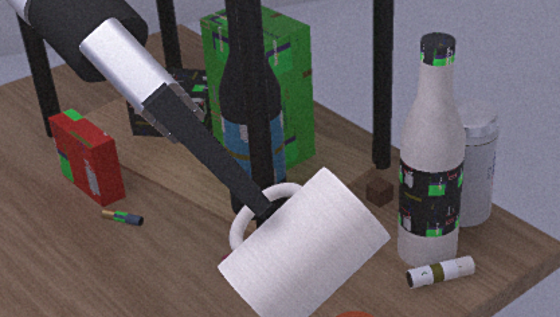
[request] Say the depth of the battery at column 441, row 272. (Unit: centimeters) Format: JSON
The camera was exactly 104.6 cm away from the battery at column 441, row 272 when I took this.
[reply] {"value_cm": 104.6}
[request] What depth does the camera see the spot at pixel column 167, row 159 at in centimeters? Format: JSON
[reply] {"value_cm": 130.7}
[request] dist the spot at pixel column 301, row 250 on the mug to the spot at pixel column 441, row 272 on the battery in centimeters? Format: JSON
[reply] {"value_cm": 38.6}
